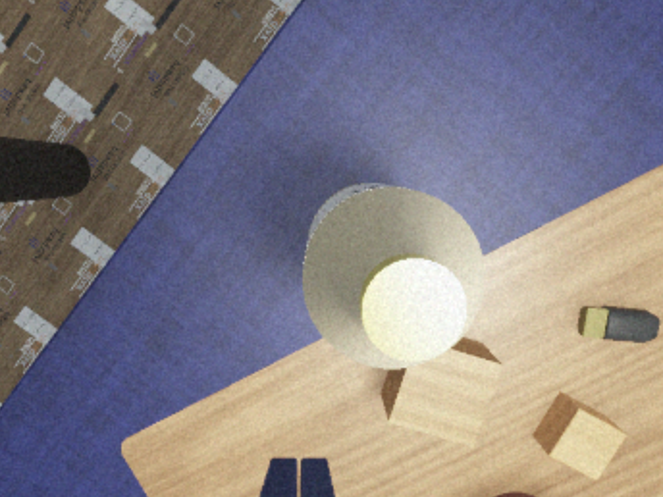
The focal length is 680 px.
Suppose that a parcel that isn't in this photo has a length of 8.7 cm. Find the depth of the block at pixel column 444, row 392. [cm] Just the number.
33.8

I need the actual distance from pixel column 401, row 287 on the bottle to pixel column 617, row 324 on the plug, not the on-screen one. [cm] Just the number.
22

